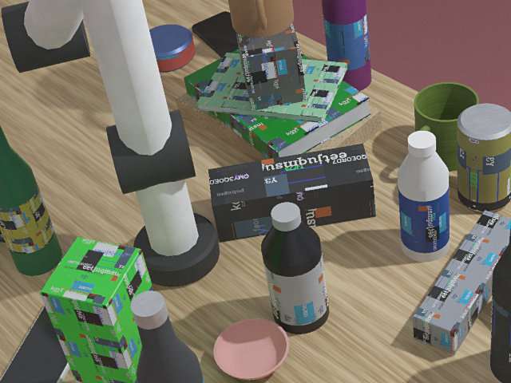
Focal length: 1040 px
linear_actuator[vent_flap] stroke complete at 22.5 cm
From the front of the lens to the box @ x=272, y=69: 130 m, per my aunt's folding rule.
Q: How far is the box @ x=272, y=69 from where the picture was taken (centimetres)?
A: It looks closer to 132.1 cm, so I'd double-check that 130 m.
